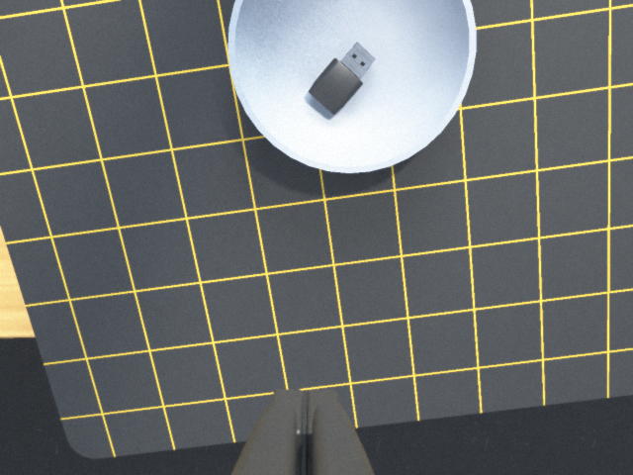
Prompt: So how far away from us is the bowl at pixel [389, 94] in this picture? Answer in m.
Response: 0.297m

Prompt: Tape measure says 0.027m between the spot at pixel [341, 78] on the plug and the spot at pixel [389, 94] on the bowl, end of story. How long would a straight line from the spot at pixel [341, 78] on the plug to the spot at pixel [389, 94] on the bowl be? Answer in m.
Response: 0.027m

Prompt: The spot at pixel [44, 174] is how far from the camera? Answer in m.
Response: 0.321m

